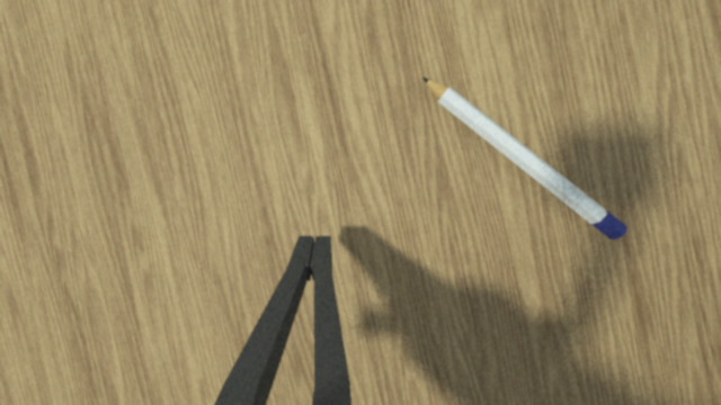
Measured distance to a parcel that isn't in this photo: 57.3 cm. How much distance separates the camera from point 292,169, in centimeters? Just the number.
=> 20
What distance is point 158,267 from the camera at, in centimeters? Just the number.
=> 22
